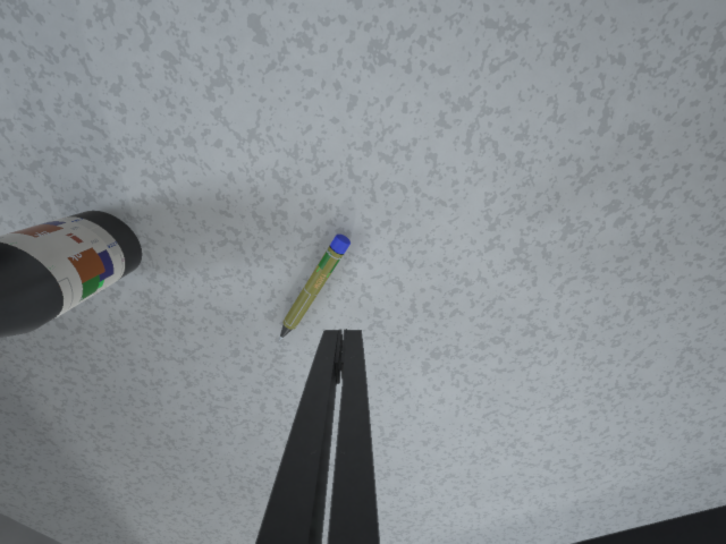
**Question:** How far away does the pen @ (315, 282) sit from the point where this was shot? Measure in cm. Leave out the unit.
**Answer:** 18.5

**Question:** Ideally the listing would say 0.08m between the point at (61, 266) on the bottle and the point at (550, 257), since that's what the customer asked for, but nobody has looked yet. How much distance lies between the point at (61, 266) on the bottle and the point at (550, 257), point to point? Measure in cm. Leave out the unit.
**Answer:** 26.3

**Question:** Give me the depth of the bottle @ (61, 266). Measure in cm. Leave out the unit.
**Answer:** 14

